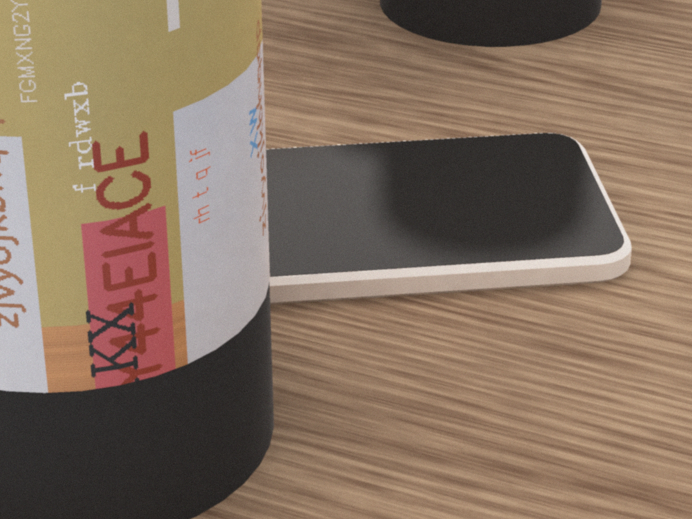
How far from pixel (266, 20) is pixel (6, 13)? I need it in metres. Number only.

0.307

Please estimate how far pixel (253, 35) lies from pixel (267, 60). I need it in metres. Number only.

0.237

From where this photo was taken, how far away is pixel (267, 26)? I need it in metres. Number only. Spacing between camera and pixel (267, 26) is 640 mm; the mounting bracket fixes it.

0.64

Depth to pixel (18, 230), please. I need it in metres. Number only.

0.365

